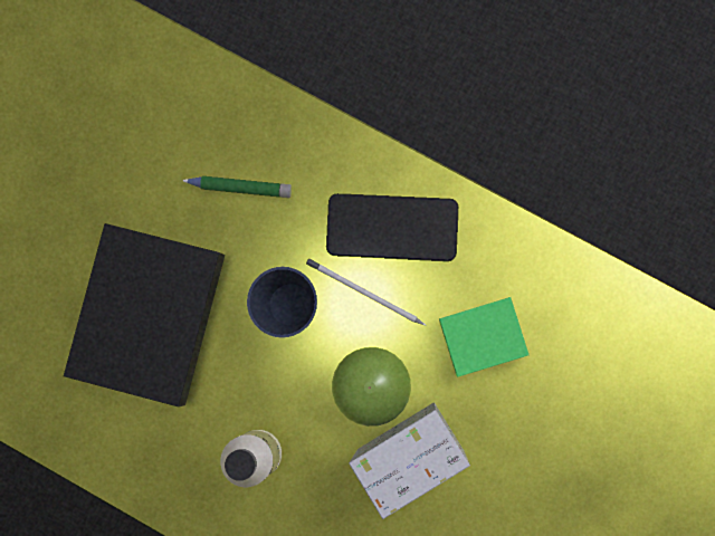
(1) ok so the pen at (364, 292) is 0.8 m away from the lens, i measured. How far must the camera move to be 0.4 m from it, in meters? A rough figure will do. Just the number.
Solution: 0.4
